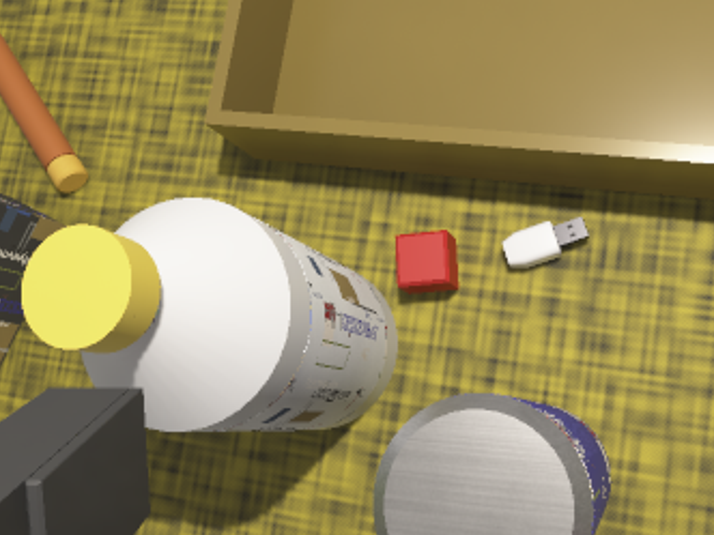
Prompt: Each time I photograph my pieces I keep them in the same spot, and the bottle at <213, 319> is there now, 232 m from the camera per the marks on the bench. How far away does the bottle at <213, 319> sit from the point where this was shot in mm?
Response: It looks closer to 232 millimeters, so I'd double-check that 232 m.

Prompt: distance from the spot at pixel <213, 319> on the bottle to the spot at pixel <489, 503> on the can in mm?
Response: Approximately 86 millimeters.

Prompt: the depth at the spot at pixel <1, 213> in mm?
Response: Around 370 millimeters.

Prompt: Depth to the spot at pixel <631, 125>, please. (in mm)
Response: Somewhere near 336 millimeters.

